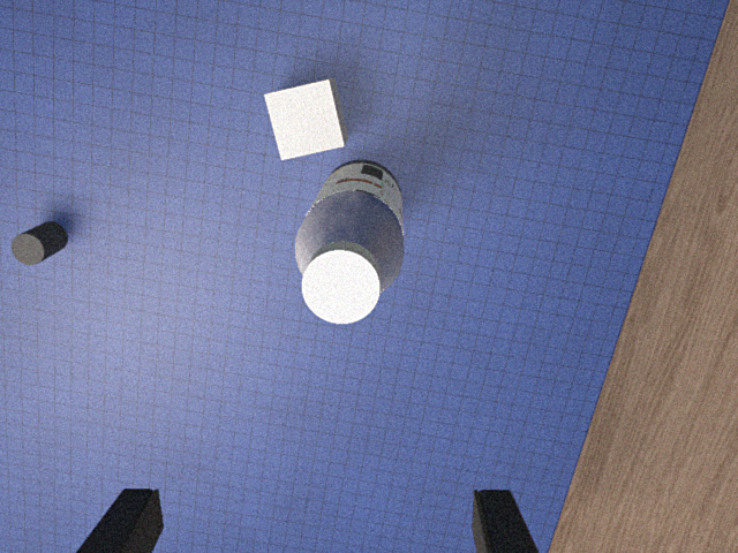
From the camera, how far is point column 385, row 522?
47.2 centimeters
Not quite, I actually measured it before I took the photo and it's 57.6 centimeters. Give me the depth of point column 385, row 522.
57.6 centimeters
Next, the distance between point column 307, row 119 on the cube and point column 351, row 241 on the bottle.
13.9 centimeters
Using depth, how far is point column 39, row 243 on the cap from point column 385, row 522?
37.5 centimeters
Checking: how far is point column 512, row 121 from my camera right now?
45.4 centimeters
